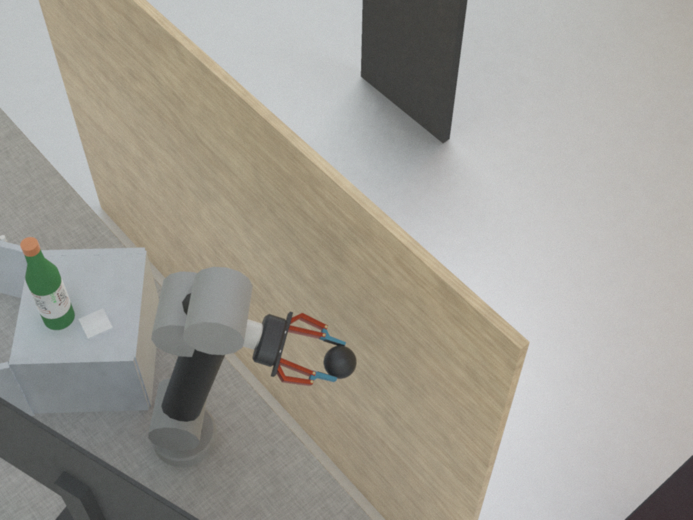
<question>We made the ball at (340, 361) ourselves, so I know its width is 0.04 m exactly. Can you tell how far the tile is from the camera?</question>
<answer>1.37 m</answer>
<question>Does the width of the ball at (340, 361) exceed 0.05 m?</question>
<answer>no</answer>
